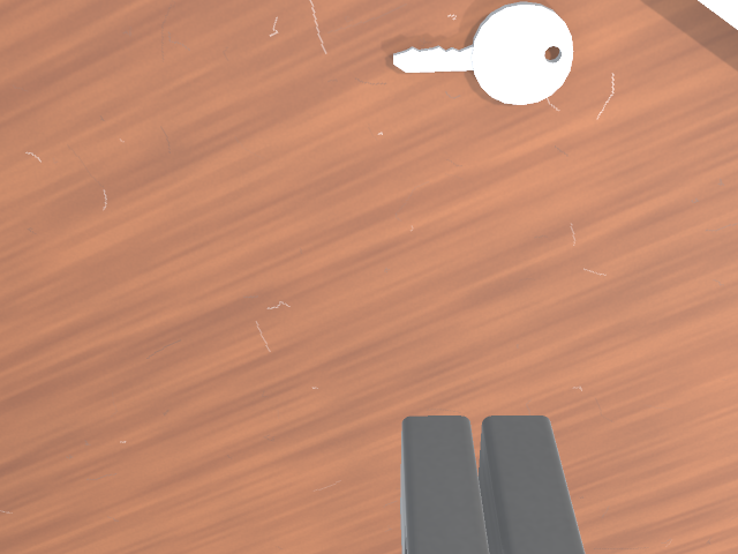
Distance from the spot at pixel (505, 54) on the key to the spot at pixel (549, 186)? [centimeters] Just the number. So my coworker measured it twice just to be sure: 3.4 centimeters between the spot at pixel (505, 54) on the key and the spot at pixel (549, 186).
3.4
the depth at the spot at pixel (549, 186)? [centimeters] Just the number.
22.3
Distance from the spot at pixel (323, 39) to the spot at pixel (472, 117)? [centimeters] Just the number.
3.7
